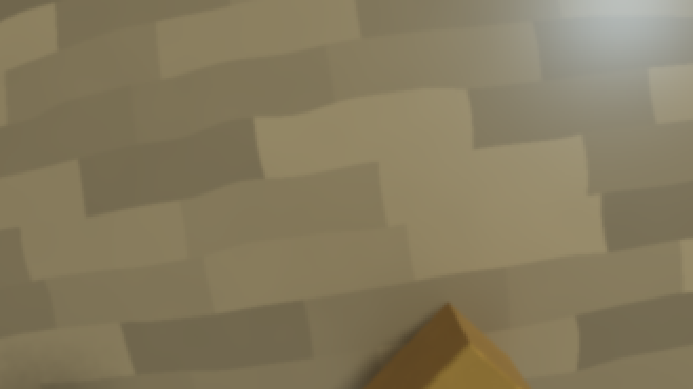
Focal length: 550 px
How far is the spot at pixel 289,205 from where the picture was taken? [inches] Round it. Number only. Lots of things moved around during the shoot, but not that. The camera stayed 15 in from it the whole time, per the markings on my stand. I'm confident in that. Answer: 15
